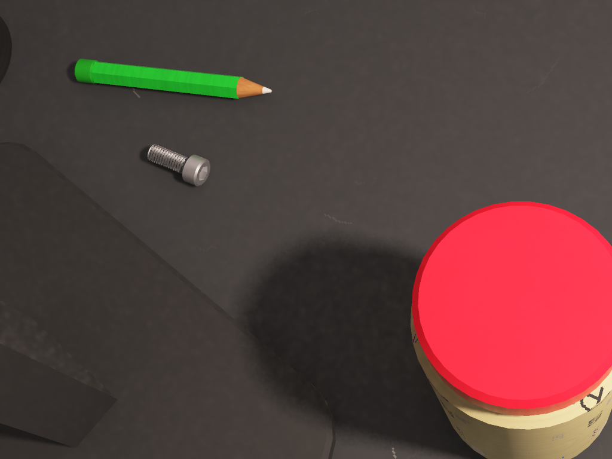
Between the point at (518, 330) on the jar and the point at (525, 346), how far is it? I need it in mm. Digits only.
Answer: 5
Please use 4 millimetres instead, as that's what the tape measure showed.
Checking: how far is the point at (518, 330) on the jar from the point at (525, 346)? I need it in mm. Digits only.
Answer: 4
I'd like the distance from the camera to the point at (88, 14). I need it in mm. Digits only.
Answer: 408
